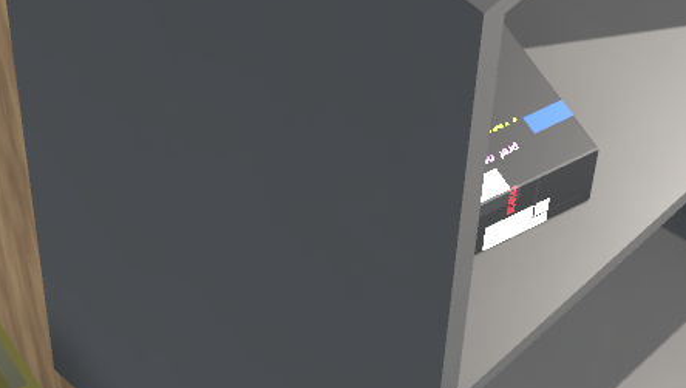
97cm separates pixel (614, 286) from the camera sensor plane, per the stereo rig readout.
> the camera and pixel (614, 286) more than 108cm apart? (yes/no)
no
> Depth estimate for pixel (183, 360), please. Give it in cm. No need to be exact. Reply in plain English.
Pixel (183, 360) sits 85cm from the camera.
